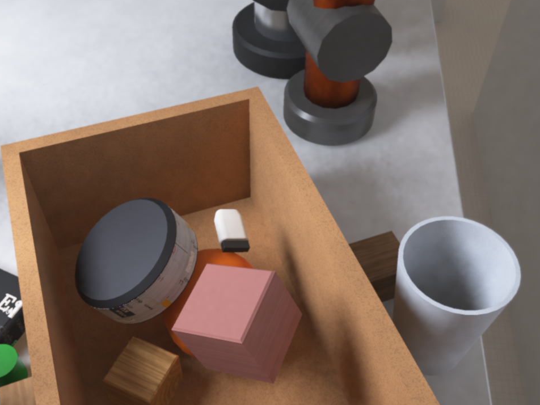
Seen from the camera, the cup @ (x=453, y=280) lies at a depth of 47 centimetres.
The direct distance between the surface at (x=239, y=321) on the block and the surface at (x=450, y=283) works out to 20 centimetres.
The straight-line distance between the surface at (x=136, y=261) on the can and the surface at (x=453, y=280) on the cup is 23 centimetres.
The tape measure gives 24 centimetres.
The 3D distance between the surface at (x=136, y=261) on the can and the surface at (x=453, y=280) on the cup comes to 24 centimetres.
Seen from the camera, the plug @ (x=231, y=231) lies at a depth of 47 centimetres.
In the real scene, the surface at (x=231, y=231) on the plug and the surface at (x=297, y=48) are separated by 31 centimetres, point to point.
